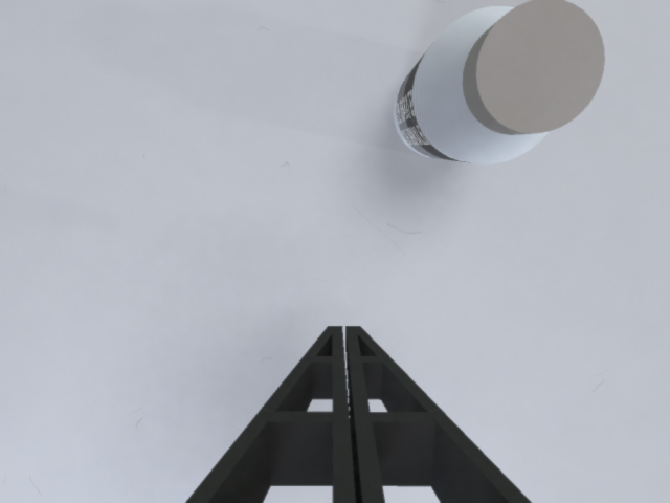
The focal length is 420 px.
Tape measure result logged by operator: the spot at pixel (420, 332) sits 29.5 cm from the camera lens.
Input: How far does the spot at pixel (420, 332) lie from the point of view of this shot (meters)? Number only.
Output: 0.295
